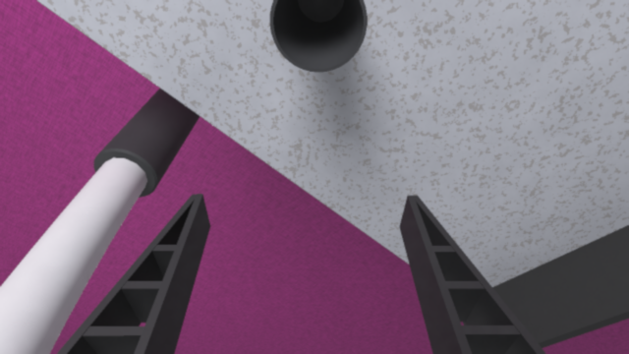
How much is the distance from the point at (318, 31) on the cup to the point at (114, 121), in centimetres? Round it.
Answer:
The distance is about 137 centimetres.
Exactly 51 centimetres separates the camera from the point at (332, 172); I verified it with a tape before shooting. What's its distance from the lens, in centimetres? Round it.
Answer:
51 centimetres, as you mentioned.
